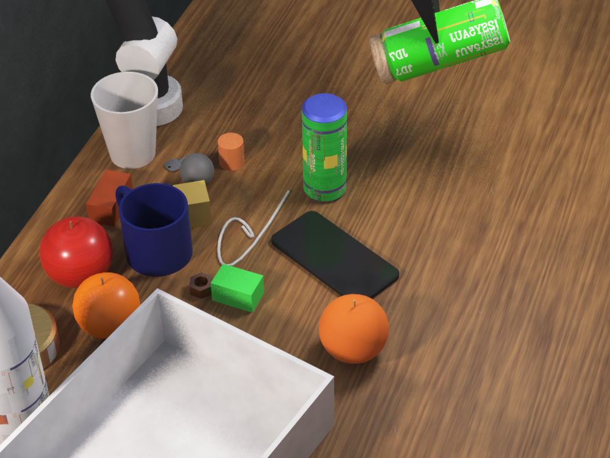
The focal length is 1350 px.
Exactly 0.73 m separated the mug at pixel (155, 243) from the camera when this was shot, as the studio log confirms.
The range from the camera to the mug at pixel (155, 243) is 0.73 m.
